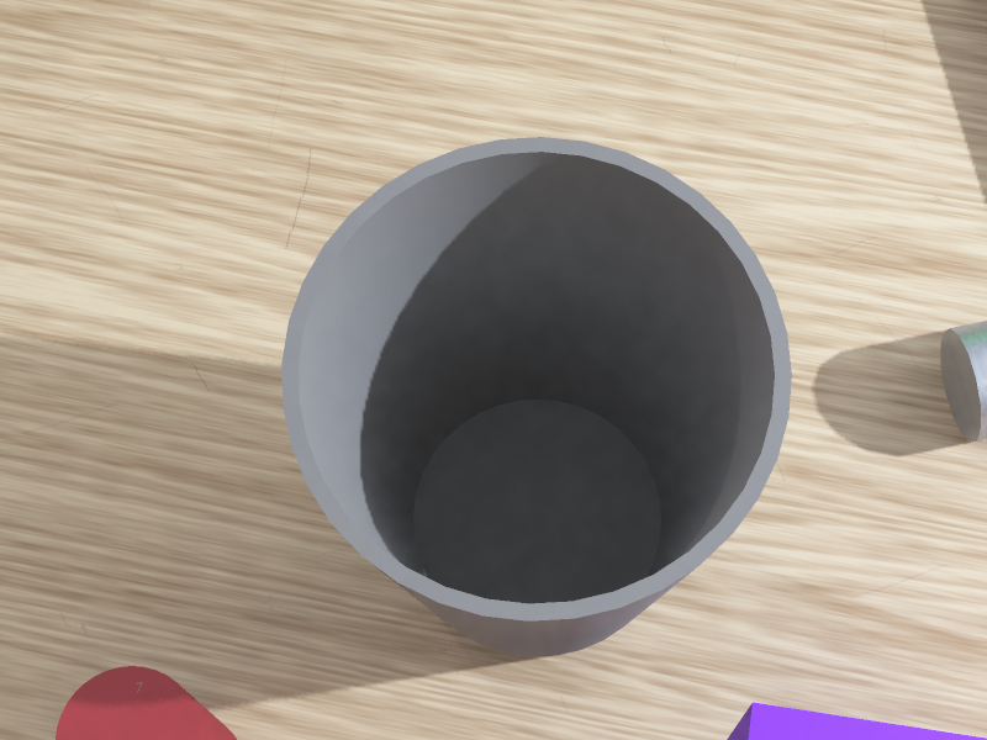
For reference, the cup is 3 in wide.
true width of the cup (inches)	3
